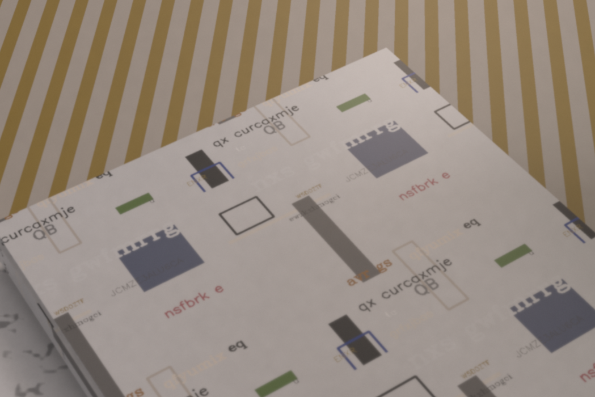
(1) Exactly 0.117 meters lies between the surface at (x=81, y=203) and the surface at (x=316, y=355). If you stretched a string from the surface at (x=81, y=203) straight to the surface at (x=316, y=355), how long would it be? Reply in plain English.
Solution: 0.117 meters
